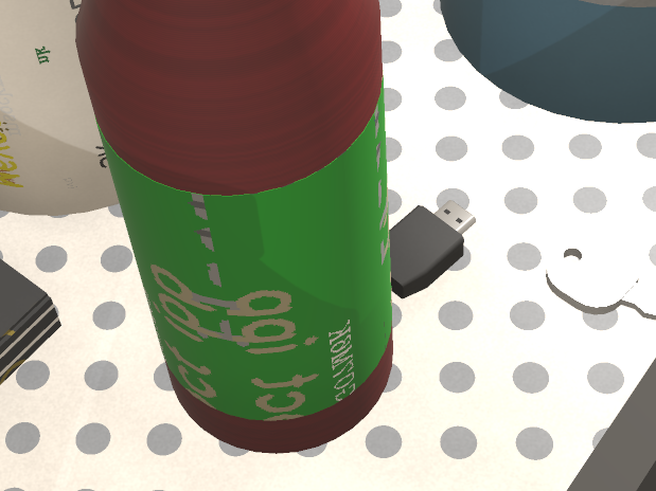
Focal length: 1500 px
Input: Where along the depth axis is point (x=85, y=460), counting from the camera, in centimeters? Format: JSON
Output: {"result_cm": 31.8}
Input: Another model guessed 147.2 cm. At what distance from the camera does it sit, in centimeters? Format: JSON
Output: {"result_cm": 31.8}
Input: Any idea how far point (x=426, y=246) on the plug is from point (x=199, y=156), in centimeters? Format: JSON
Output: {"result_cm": 11.2}
